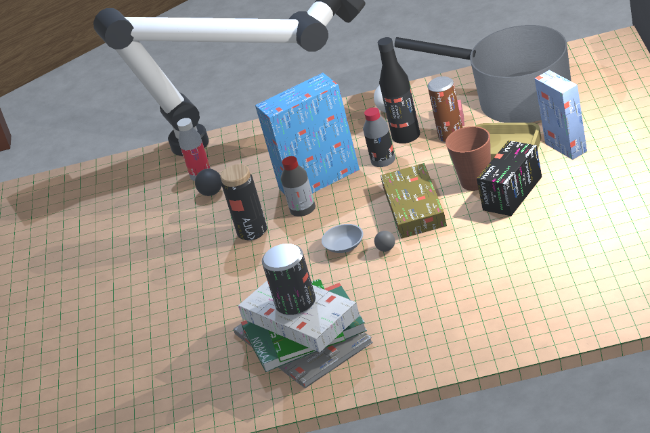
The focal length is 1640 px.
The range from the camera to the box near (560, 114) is 10 feet.
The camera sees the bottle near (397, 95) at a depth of 11 feet.
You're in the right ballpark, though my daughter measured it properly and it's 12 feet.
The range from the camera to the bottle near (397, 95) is 12 feet.
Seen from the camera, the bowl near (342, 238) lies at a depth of 11 feet.
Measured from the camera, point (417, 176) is 12 feet away.
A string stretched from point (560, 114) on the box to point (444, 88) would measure 1 foot.
